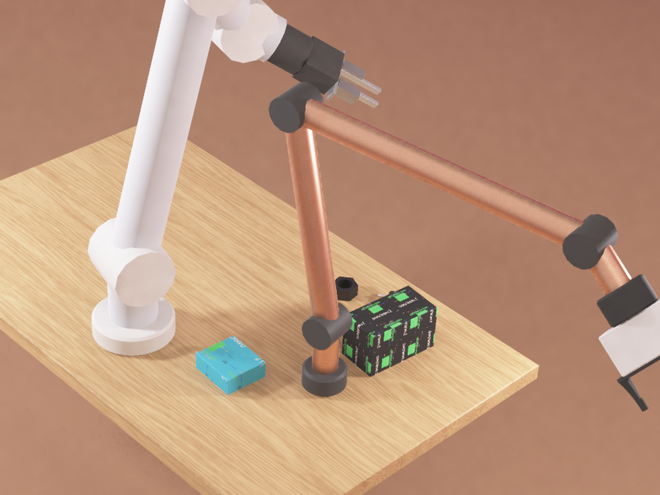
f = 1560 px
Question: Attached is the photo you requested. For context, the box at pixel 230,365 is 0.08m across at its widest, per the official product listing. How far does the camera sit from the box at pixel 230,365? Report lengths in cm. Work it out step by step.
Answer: True span = 8.0 cm (as stated)
Opposite edges: (207, 376), (253, 353)
Apparent span = √((253 - 207)² + (376 - 353)²) = 51 px
Distance = focal length · true span / apparent span = 1560 · 8.0 / 51 = 244.7 cm
